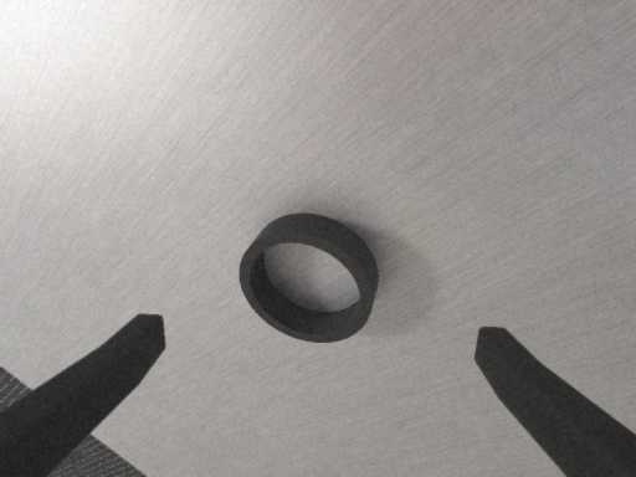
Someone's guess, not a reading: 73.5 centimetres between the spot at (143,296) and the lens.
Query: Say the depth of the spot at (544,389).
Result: Approx. 10 centimetres
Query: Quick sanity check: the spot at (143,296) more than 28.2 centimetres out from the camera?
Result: Yes
